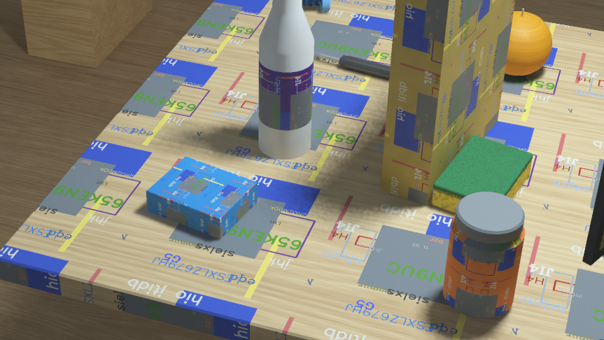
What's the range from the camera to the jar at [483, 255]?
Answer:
1021 millimetres
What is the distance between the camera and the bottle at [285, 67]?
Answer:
1204 millimetres
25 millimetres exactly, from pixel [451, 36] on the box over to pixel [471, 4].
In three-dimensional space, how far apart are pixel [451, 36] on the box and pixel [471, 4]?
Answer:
25 millimetres
